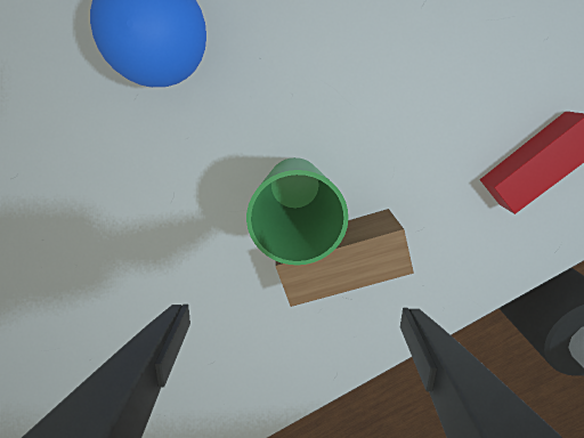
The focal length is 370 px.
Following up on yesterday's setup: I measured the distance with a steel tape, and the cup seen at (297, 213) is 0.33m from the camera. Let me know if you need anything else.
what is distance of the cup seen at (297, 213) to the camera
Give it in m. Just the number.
0.33

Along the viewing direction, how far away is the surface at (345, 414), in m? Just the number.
1.48

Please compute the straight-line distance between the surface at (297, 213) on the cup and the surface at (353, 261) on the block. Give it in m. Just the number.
0.06

